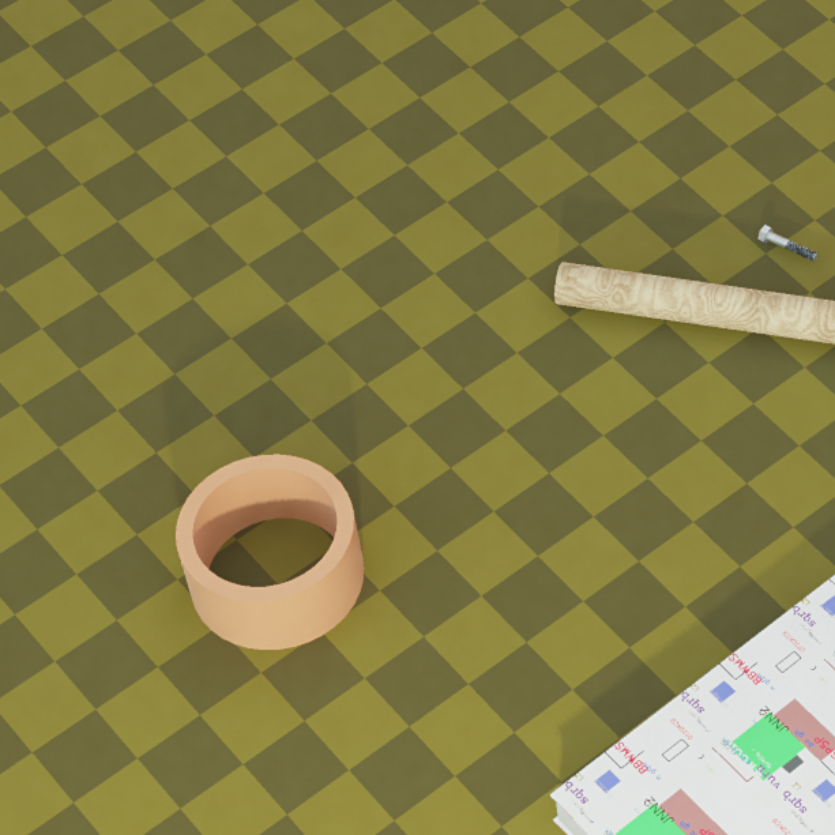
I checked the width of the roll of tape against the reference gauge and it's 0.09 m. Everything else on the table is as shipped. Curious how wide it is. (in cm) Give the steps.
True size = 9.0 cm (given)
So the width is 9.0 cm.
